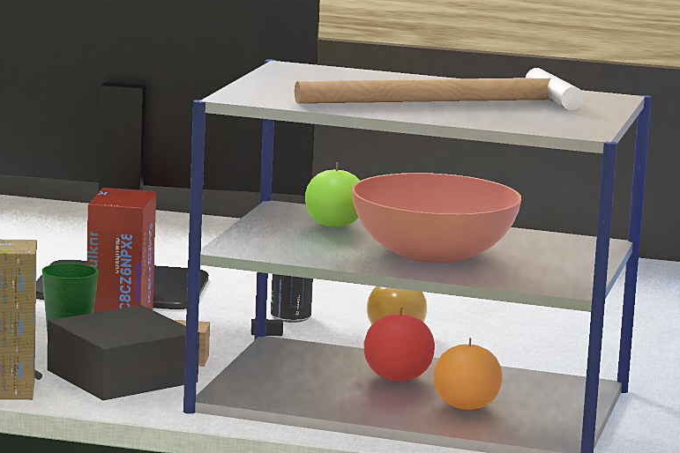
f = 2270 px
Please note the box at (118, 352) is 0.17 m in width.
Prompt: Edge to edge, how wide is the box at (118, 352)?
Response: 0.17 m

